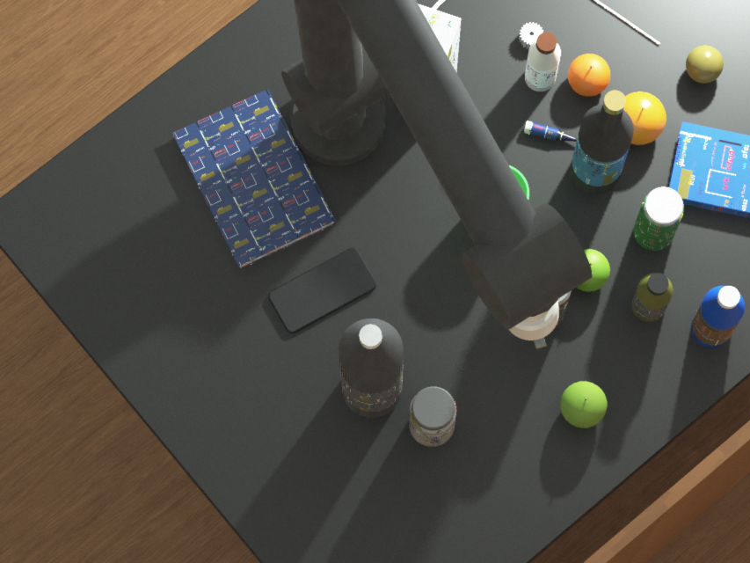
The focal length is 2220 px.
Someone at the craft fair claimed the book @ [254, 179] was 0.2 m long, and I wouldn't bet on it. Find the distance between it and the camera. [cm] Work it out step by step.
Actual span ≈ 23.4 cm
Opposite edges: (221, 111), (288, 246)
Span in the image = √((288 - 221)² + (246 - 111)²) = 151 px
Distance = focal length × actual span / span in the image = 2220 × 23.4 / 151 = 344.0 cm
